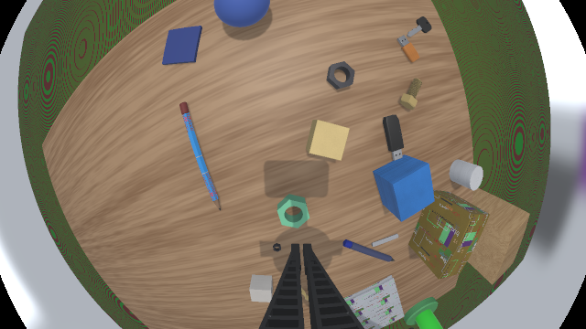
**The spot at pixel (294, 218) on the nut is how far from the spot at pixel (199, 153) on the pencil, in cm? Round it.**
About 13cm.

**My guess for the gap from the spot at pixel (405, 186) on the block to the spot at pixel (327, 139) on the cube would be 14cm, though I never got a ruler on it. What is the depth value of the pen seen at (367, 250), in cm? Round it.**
23cm, roughly.

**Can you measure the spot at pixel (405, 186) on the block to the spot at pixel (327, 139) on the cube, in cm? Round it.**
Approximately 9cm.

